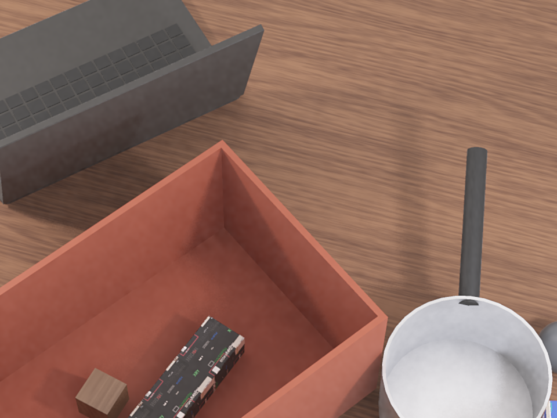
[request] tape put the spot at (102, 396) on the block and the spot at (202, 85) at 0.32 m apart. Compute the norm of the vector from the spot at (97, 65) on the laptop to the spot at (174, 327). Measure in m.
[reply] I get 0.31 m.
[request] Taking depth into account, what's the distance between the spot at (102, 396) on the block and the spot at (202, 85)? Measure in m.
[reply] 0.32 m, as you mentioned.
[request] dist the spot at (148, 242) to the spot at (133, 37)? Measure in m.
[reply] I get 0.29 m.
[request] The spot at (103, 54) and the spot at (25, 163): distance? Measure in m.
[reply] Straight line: 0.22 m.
